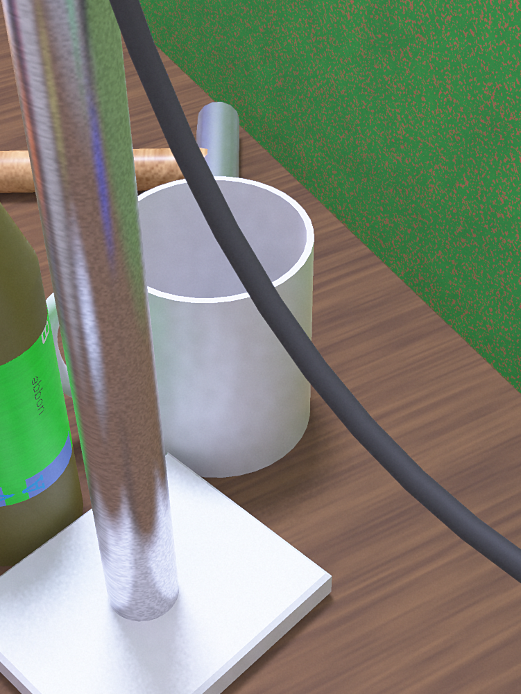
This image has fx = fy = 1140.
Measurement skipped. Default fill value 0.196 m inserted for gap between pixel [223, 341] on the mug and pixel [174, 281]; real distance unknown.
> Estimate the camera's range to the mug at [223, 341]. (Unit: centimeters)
47 centimetres
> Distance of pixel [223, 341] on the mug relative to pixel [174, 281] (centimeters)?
9.1 centimetres
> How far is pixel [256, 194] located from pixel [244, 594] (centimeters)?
17.9 centimetres
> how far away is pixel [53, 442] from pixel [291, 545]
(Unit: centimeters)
10.9 centimetres
